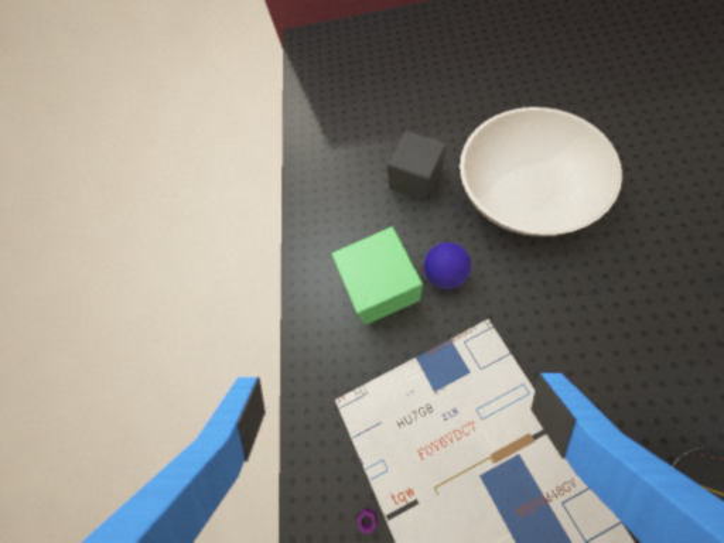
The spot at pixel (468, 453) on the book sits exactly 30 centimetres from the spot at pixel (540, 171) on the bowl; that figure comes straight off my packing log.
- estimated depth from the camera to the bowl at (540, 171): 35 centimetres
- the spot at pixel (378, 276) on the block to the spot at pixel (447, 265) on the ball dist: 7 centimetres
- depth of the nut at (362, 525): 27 centimetres
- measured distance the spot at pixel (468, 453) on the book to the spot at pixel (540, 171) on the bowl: 30 centimetres
